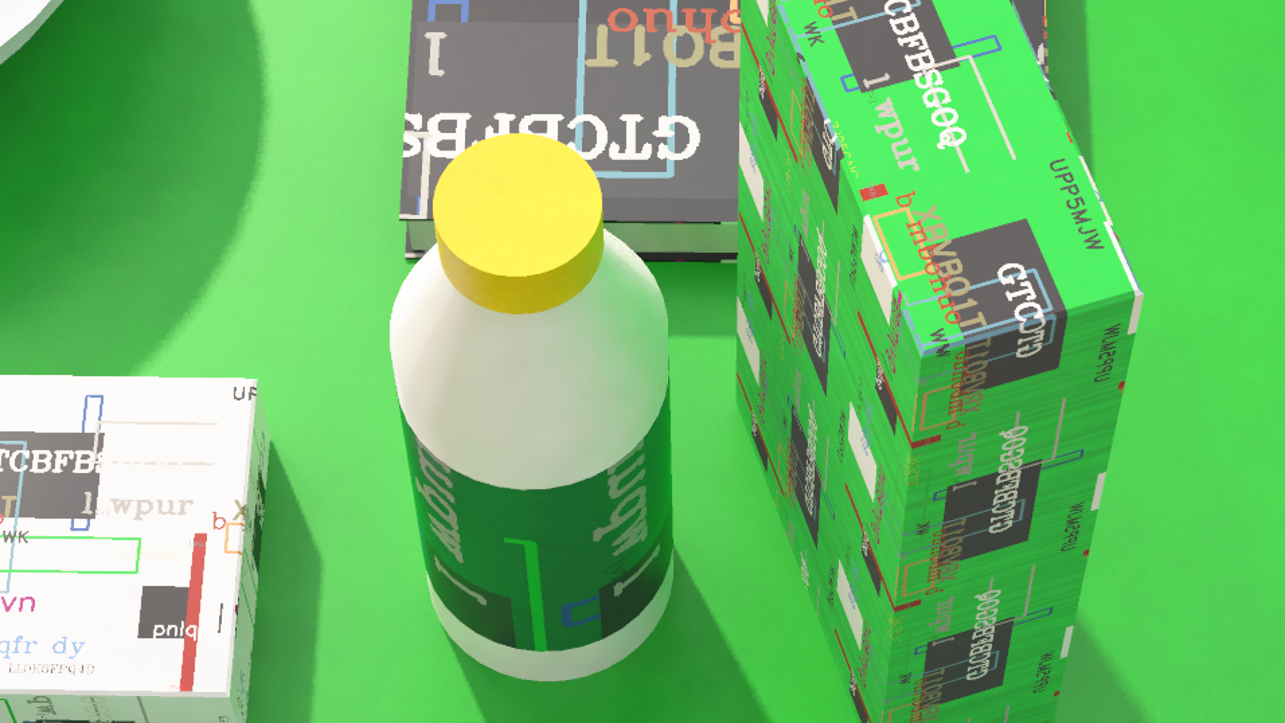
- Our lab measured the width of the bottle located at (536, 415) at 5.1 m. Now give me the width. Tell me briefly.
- That 5.1 m doesn't fit this picture. I'd estimate 5.1 centimeters.
